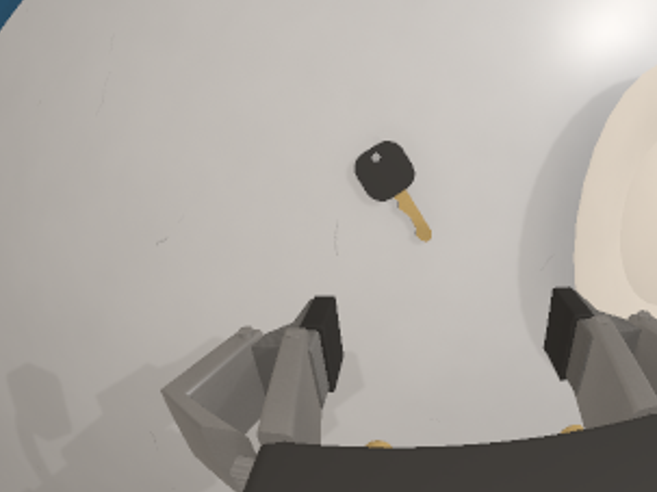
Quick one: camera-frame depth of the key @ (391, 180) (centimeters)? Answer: Measured from the camera, the key @ (391, 180) is 16.5 cm away.
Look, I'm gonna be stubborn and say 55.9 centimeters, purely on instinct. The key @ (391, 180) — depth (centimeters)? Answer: The key @ (391, 180) is at a depth of 16.5 cm.
